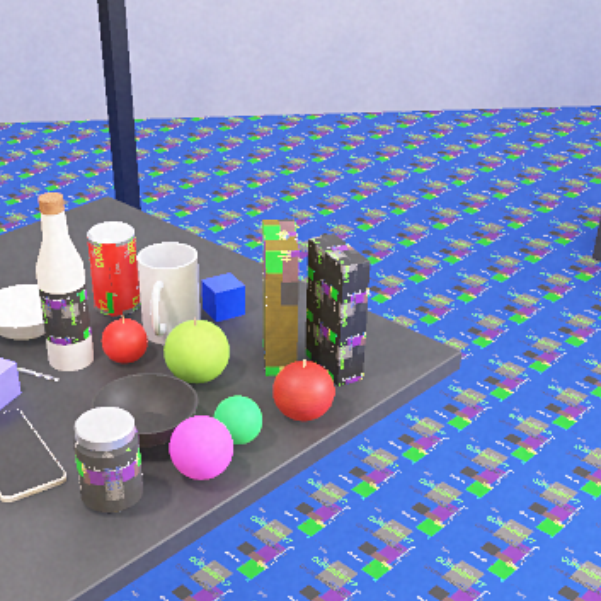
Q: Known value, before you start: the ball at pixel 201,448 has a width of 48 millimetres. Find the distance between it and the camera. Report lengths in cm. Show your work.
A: Actual span = 4.8 cm (from the question)
Endpoints: (171, 447), (232, 447)
Span in pixels = 232 - 171 = 61 px
Focal length ≈ 990 px
Distance from the camera = focal length * actual span / span in pixels = 990 * 4.8 / 61 = 77.9 cm
